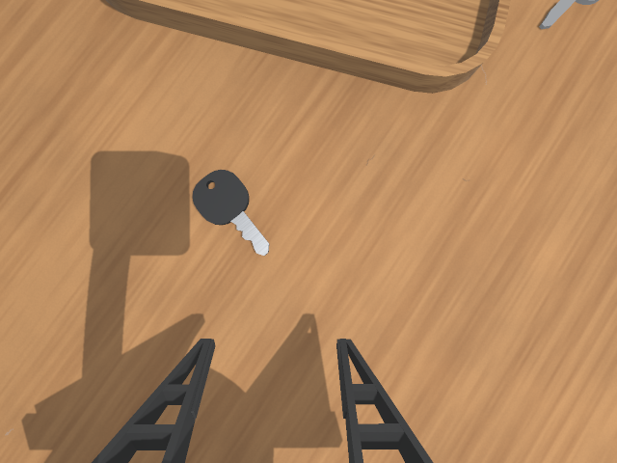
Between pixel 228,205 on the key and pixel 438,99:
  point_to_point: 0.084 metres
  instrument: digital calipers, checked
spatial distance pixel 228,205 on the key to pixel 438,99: 0.084 metres
